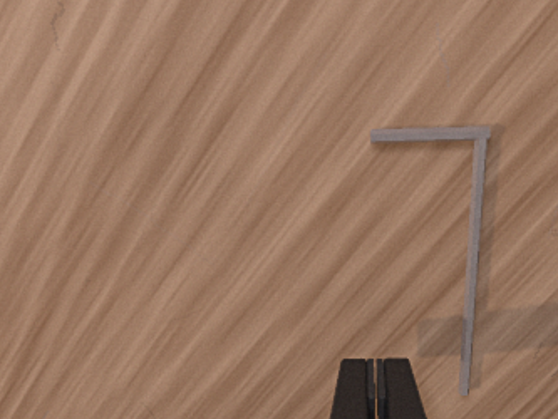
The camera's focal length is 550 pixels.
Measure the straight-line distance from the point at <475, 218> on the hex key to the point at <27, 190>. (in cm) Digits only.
12
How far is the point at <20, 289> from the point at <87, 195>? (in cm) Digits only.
4
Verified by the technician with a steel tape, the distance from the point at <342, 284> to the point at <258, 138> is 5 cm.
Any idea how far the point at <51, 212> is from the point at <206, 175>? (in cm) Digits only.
5
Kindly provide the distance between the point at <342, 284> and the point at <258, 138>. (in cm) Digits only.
5
